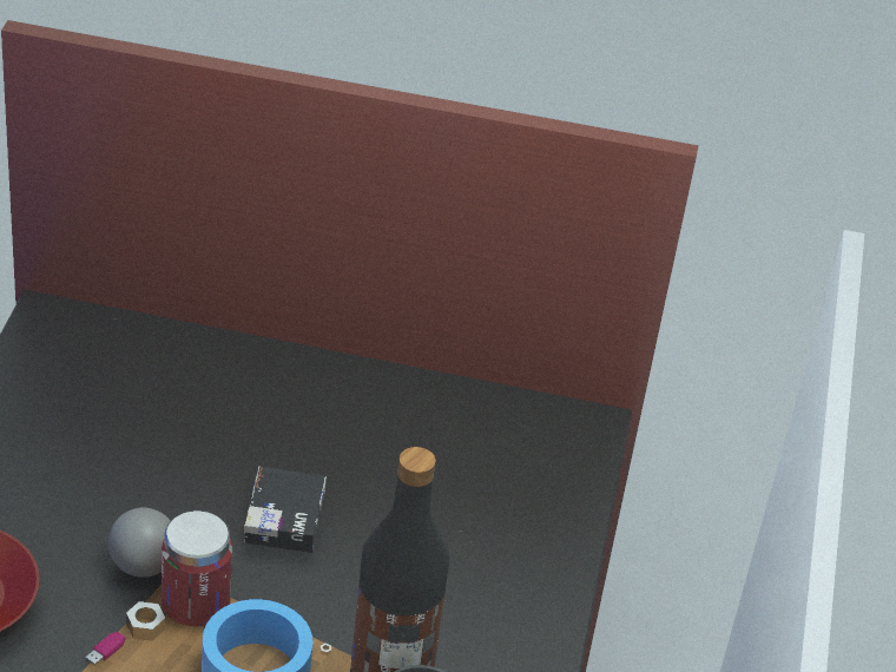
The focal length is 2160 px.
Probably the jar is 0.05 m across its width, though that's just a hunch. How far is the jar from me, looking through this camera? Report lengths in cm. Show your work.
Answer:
True size ≈ 6.4 cm
Opposite edges: (162, 568), (231, 568)
Size in the image = 231 - 162 = 69 px
Distance from the camera = focal length × true size / size in the image = 2160 × 6.4 / 69 = 200.3 cm
